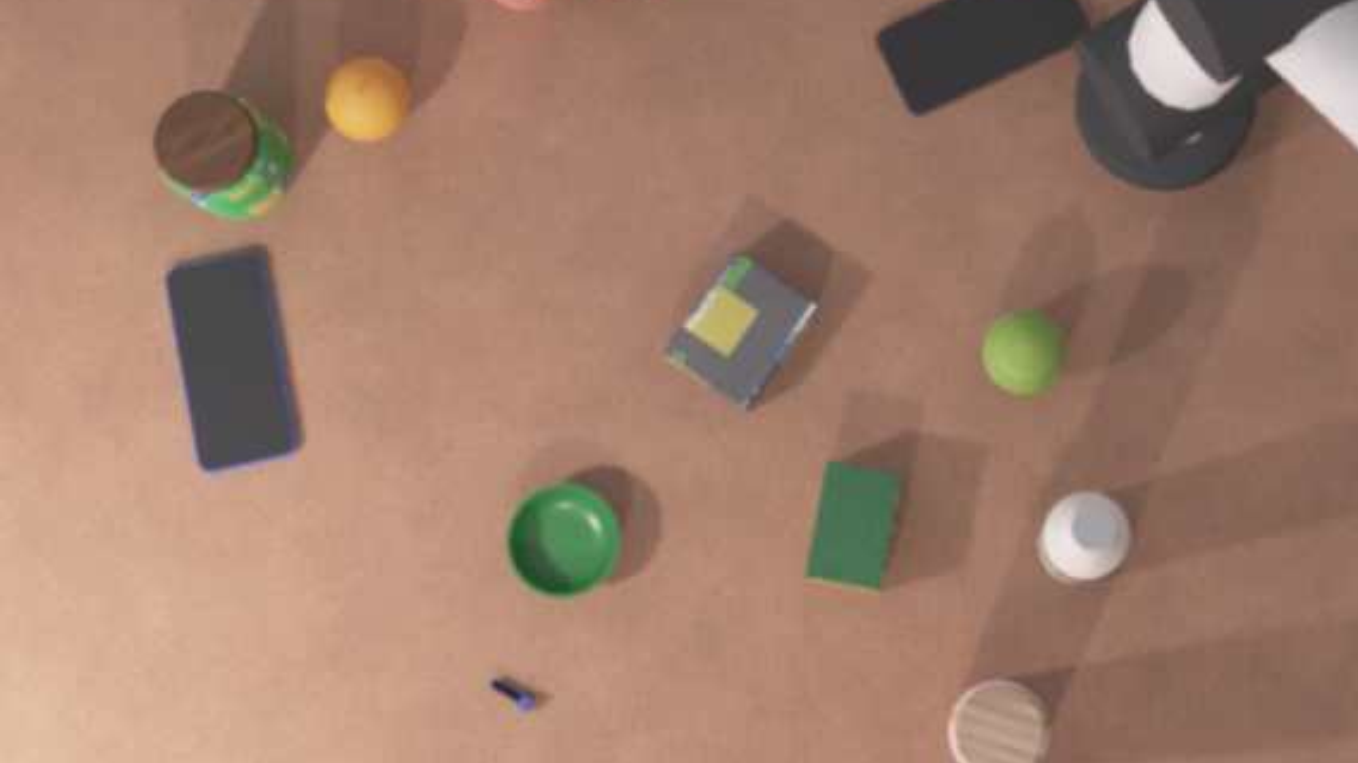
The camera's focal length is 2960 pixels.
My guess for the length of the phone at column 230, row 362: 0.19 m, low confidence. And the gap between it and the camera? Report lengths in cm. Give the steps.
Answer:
Real size ≈ 15.9 cm
Edge pixels: (212, 260), (250, 465)
Apparent size = √((250 - 212)² + (465 - 260)²) = 208 px
Distance from the camera = focal length × real size / apparent size = 2960 × 15.9 / 208 = 226.3 cm
